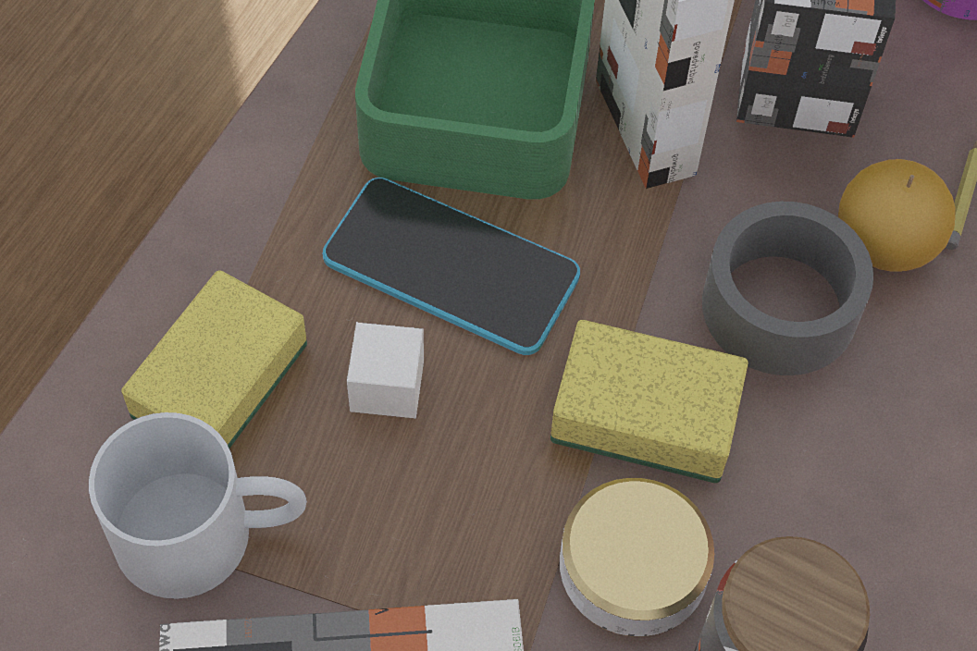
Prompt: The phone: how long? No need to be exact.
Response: 15cm

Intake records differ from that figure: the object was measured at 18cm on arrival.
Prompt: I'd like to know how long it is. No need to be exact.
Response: 18cm

